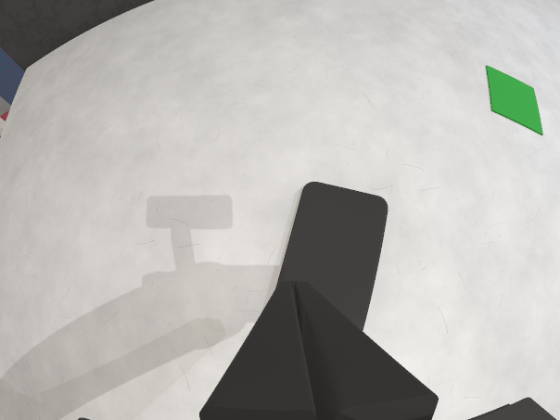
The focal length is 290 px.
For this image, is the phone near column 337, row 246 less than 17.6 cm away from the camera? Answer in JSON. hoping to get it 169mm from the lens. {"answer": false}
